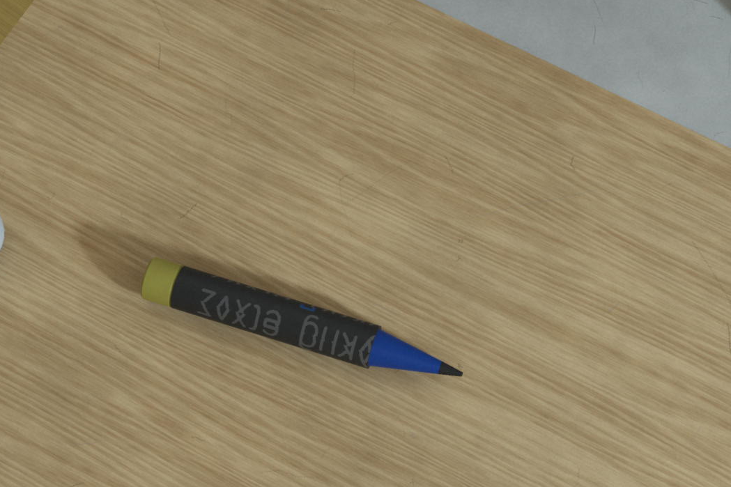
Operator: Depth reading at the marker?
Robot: Approx. 87.8 cm.
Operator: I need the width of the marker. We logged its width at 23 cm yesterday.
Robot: That 23 cm doesn't fit this picture. I'd estimate 1.7 cm.
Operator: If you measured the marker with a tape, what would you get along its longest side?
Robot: Approx. 13.1 cm.
